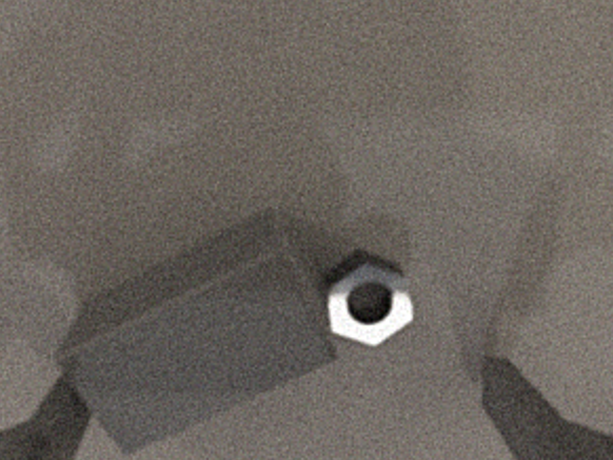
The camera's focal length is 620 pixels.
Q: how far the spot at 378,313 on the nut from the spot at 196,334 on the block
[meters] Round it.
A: Somewhere around 0.05 m.
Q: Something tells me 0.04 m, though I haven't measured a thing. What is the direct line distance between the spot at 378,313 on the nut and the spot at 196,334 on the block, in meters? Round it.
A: ~0.05 m
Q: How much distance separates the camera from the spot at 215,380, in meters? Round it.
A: Roughly 0.14 m from the viewpoint.
